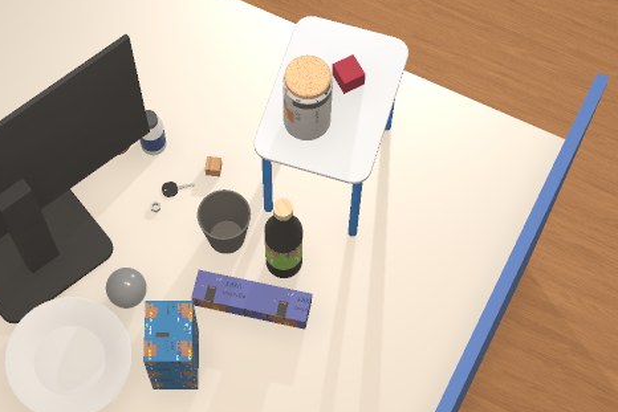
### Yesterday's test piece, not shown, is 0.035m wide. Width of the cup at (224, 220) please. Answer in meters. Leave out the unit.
0.09

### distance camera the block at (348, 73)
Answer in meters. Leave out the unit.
2.1

